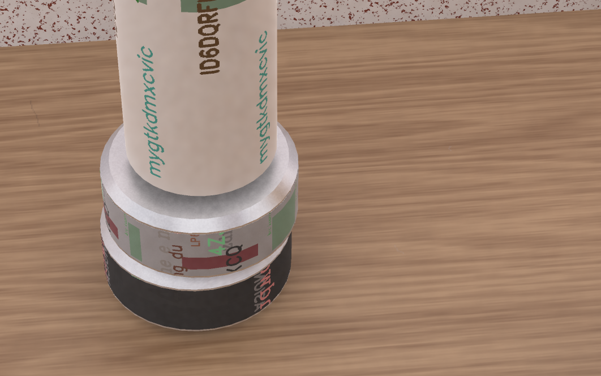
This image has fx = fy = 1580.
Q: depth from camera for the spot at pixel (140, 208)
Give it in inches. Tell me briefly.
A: Around 25.6 inches.
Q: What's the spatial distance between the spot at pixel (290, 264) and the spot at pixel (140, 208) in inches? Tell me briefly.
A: Looks like 3.5 inches.
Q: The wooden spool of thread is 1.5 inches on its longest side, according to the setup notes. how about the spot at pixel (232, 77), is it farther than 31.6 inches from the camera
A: no
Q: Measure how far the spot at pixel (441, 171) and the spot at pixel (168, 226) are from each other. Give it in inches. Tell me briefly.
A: ~6.9 inches
